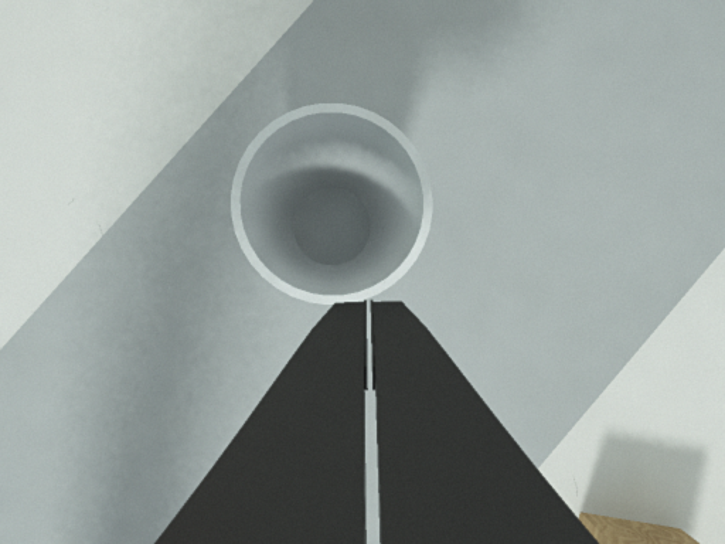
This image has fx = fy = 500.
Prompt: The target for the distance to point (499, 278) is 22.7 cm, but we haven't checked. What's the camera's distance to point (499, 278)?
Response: 27.1 cm.

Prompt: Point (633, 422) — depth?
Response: 27.8 cm.

